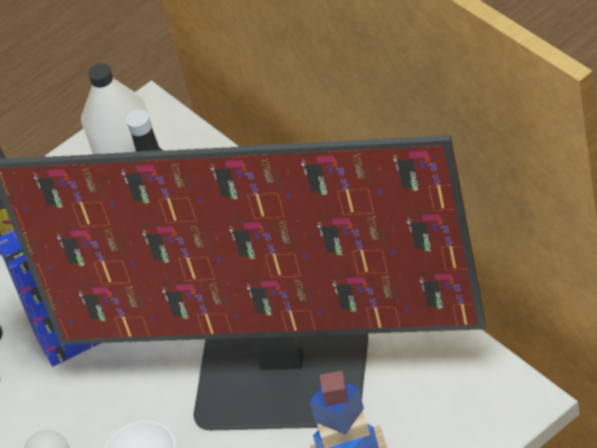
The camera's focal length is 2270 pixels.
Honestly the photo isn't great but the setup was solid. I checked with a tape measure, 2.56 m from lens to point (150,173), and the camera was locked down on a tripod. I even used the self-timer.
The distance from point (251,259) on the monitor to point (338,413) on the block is 0.21 m.
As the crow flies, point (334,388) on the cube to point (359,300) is 0.16 m.
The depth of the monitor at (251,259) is 2.65 m.
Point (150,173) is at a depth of 2.56 m.
